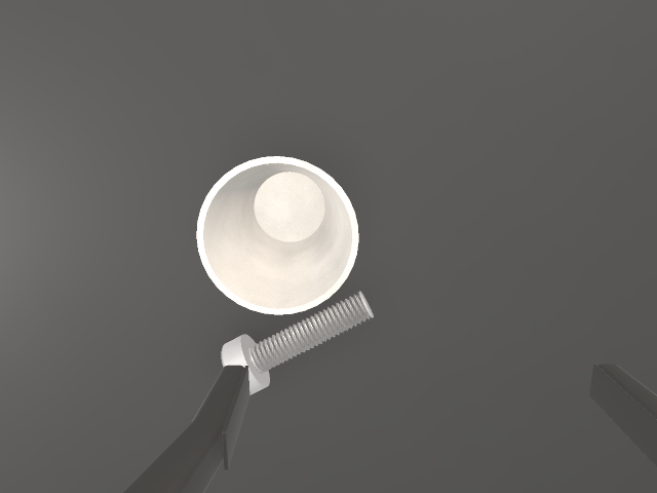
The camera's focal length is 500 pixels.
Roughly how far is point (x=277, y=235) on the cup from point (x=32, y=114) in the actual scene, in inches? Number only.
6.7
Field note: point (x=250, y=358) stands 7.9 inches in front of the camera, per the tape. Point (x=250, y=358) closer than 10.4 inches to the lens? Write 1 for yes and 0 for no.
1
